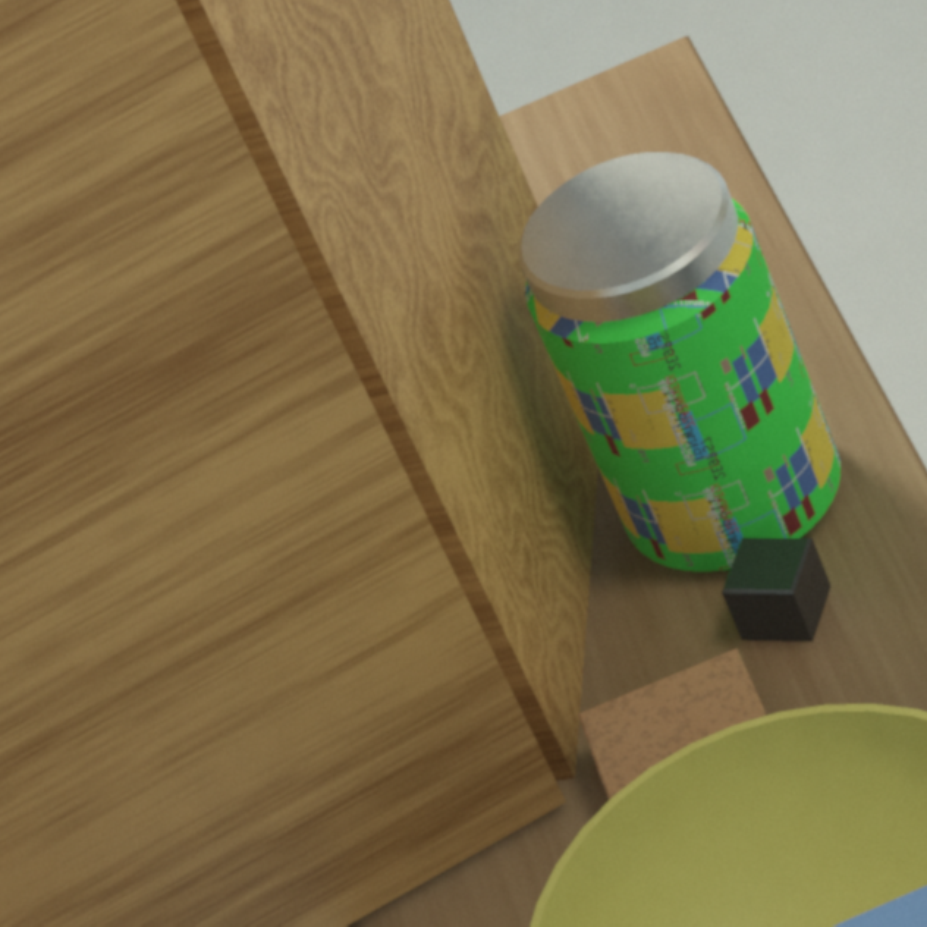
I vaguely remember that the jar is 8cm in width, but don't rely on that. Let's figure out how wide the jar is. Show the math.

Depth ≈ 114.4 cm
Endpoints: (572, 406), (783, 314)
Size in the image = sqrt((783 - 572)^2 + (406 - 314)^2) = 230 px
Focal length ≈ 3210 px
Real size = depth * size in the image / focal length = 114.4 * 230 / 3210 = 8.2 cm
